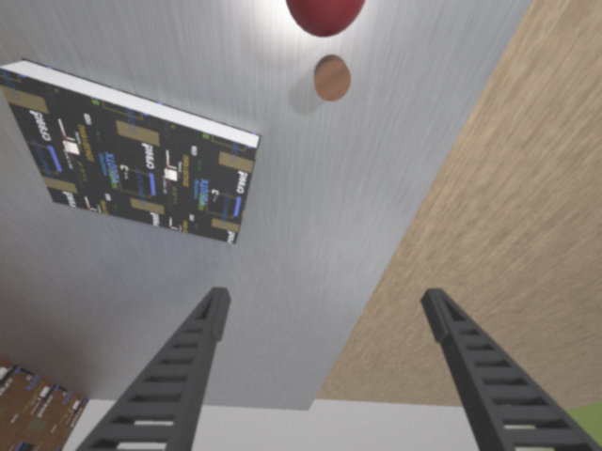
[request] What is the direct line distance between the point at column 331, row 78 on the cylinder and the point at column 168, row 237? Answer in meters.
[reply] 0.316 m.
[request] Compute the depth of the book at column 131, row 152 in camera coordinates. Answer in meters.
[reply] 0.246 m.
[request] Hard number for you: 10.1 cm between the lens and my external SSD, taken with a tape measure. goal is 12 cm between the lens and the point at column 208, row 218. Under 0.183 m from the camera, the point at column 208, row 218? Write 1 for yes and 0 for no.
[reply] 0
